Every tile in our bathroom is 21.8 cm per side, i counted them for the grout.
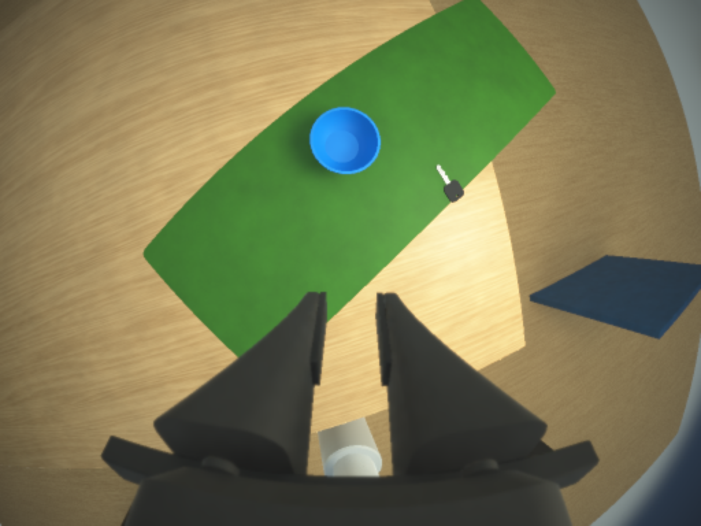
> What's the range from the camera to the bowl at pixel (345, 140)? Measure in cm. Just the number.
37.8
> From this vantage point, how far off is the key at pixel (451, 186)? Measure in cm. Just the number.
40.9
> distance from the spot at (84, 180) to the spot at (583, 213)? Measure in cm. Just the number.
224.7
